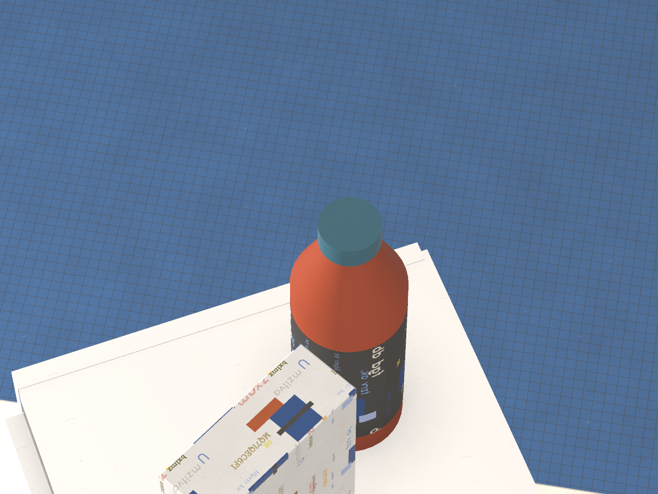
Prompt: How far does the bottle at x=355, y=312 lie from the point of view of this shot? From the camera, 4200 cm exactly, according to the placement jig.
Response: That 4200 cm doesn't fit this picture. I'd estimate 129 cm.

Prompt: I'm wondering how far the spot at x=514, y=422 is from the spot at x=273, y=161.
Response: 44 cm.

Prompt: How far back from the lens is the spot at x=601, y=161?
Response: 322 cm.

